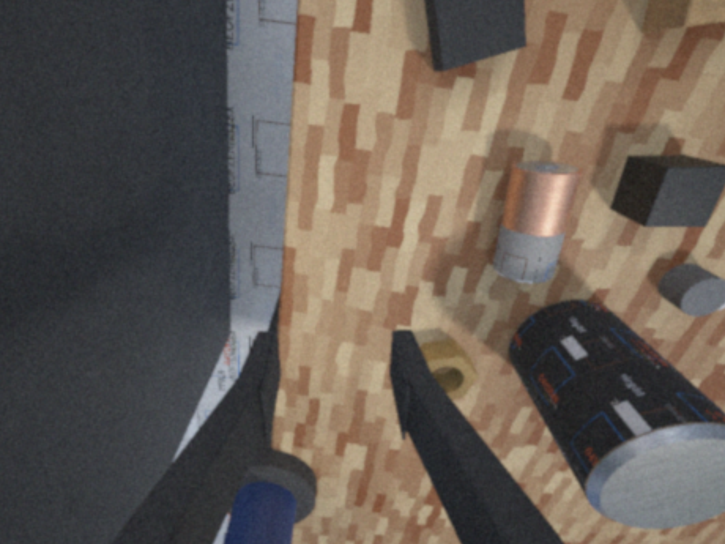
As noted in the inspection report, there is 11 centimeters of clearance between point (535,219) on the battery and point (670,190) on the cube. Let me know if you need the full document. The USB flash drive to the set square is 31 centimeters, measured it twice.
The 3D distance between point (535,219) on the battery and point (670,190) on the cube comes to 11 centimeters.
